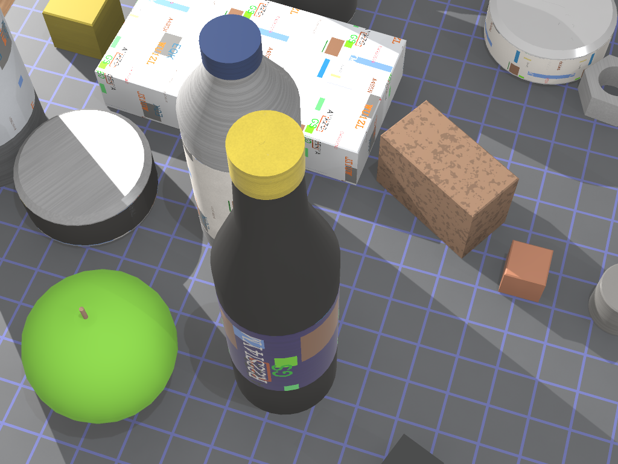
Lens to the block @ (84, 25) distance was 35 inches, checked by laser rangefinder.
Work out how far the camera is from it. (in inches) 35 inches, as you mentioned.
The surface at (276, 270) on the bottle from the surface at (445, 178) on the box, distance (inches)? 10 inches
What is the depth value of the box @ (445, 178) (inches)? 31 inches from the camera.
